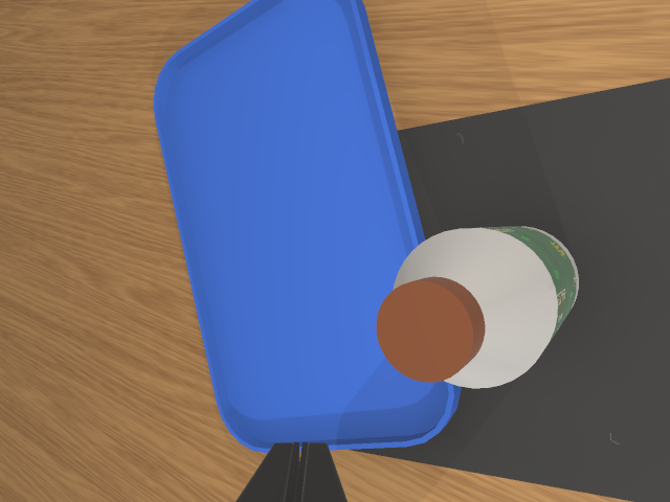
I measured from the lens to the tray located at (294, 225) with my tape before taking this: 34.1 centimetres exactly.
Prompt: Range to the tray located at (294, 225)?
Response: No need to estimate: it's 34.1 centimetres.

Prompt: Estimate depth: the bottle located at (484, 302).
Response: Depth: 15.3 centimetres.

